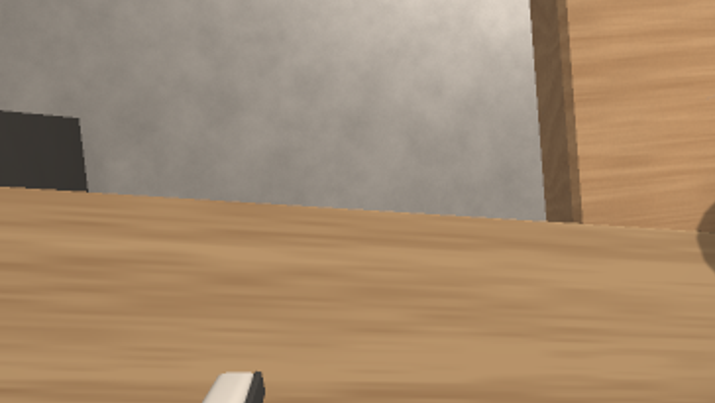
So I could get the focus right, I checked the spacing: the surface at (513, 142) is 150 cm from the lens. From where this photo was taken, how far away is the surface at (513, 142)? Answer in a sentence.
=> The scene depth at the surface at (513, 142) is 150 cm.
